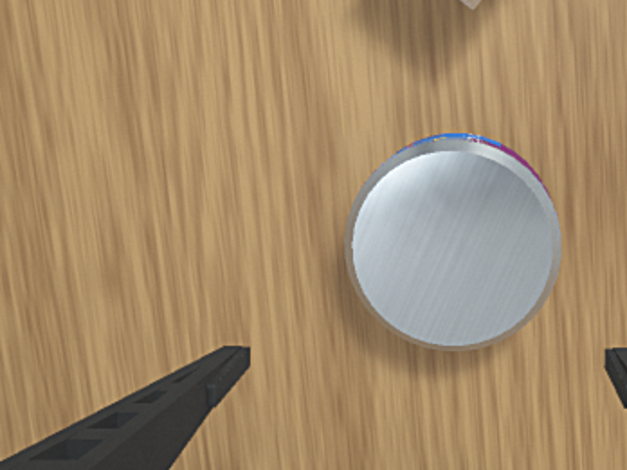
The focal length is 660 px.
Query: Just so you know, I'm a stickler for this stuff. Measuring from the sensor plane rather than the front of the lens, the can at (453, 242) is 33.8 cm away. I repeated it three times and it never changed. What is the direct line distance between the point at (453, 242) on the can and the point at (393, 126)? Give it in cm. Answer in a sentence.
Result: It comes to 8.2 cm.
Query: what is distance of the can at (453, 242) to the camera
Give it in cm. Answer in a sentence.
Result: It's 33.8 cm.
